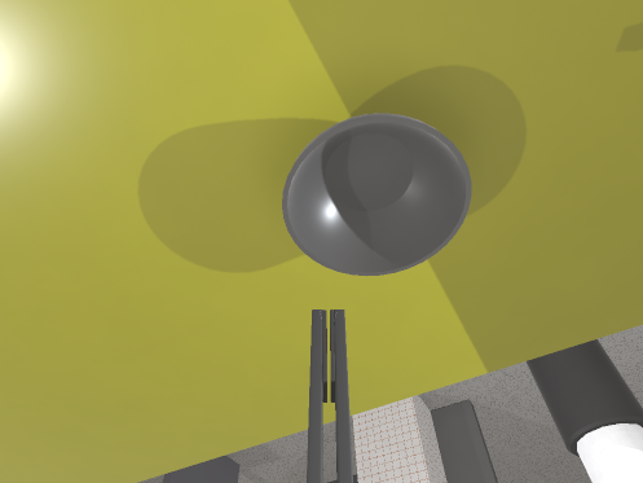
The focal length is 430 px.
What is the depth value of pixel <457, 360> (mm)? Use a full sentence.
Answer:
The range from the camera to pixel <457, 360> is 402 mm.
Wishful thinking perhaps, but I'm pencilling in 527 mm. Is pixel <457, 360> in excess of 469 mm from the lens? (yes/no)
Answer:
No.
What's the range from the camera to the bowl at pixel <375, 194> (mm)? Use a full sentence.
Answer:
Relative to the camera, the bowl at pixel <375, 194> sits at a depth of 281 mm.
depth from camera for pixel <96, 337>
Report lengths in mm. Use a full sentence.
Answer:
In camera coordinates, pixel <96, 337> has a depth of 369 mm.
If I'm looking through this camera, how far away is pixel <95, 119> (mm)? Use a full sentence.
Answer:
Along the camera's viewing axis, pixel <95, 119> is 249 mm out.
